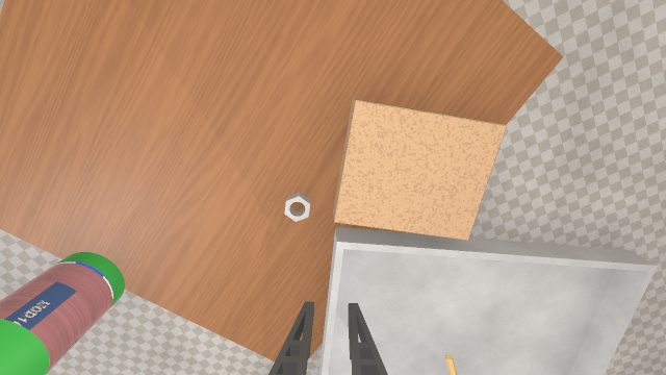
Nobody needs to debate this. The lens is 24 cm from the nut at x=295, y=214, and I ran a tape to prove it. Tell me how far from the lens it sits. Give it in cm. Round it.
24 cm

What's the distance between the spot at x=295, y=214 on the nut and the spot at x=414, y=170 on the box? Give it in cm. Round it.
Around 10 cm

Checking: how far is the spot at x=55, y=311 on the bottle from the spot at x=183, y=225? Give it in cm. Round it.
Around 9 cm

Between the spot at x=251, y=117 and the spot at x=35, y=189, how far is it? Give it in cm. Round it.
Around 18 cm

